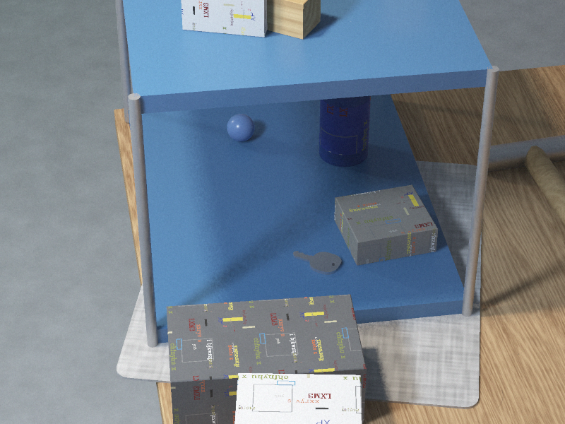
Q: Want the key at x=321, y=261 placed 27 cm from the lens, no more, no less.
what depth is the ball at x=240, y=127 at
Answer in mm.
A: Seen from the camera, the ball at x=240, y=127 lies at a depth of 1466 mm.
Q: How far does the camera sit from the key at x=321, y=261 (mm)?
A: The distance between the lens and the key at x=321, y=261 is 1322 mm.
